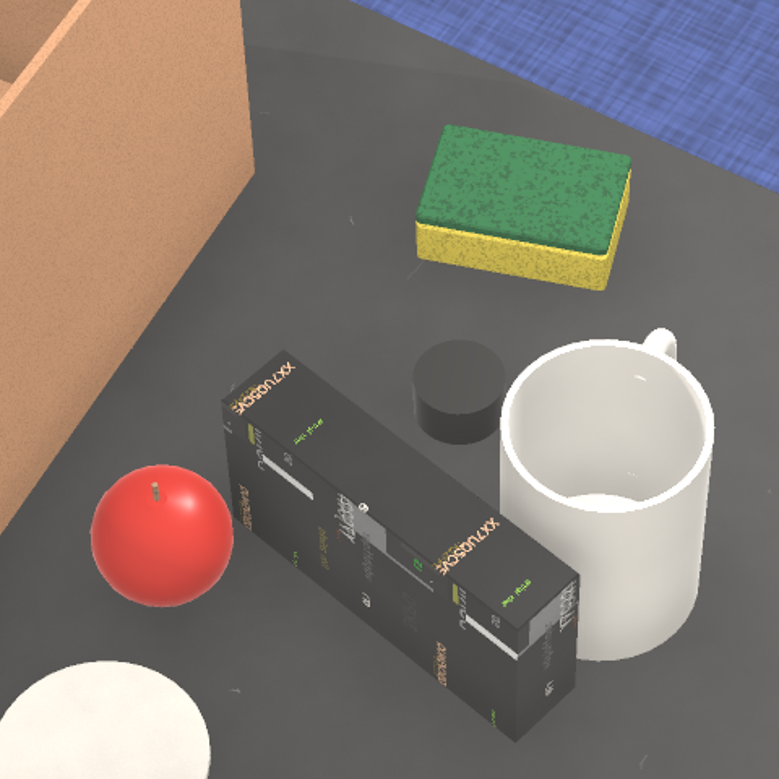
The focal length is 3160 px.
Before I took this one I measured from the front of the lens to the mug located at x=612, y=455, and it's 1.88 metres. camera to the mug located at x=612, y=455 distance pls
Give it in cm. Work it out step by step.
Depth ≈ 188.0 cm (from the question)
No estimate is needed, so the answer is 188.0 cm.
